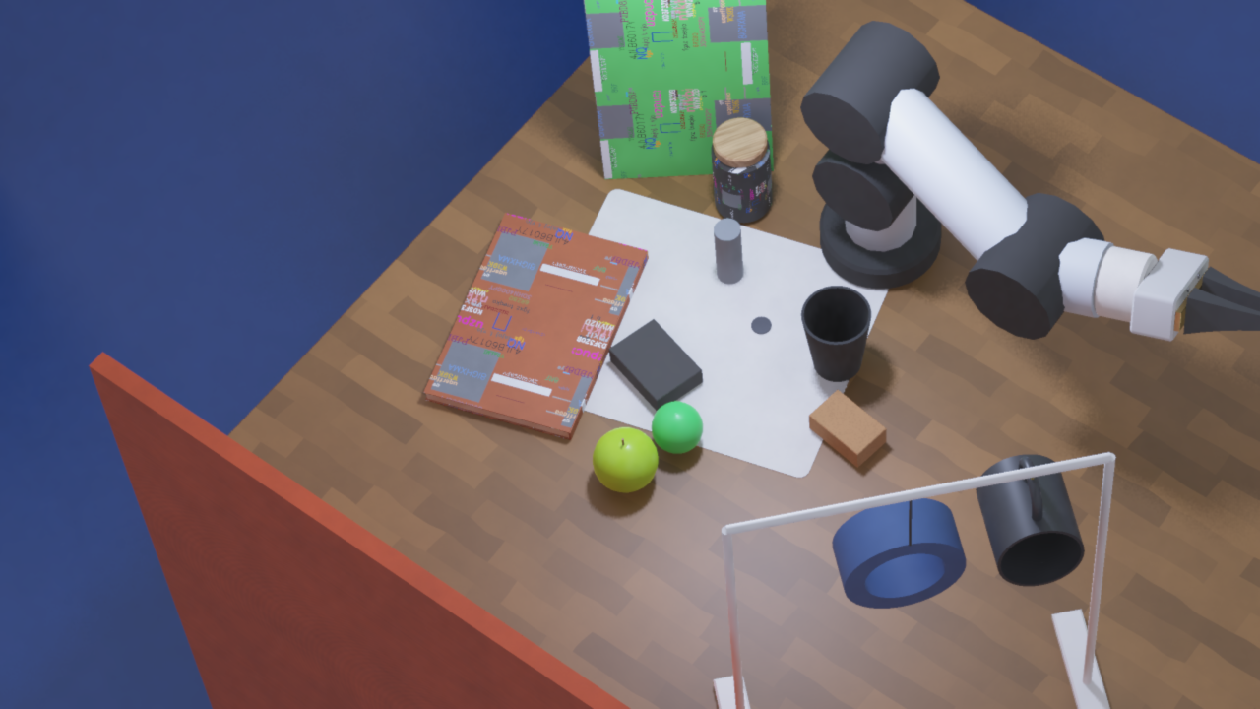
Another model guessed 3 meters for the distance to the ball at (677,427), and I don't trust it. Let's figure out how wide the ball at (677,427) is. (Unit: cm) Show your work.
Distance: about 356.1 cm
Edges: (652, 427), (703, 427)
Span in the image = 703 - 652 = 51 px
Focal length: about 3470 px
Physical span = distance * span in the image / focal length = 356.1 * 51 / 3470 = 5.2 cm
